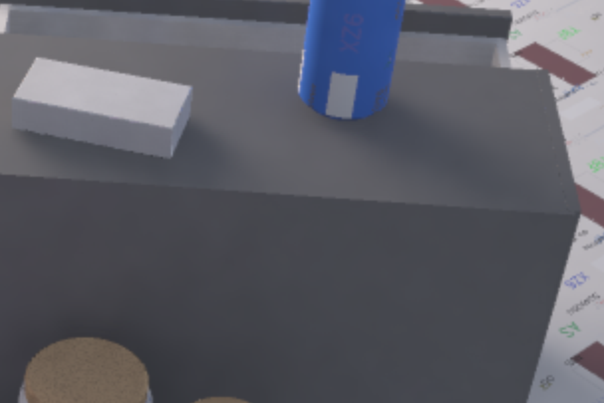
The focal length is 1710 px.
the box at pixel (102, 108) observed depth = 1.11 m.
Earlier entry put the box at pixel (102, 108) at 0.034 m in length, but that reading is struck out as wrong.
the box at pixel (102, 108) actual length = 0.114 m.
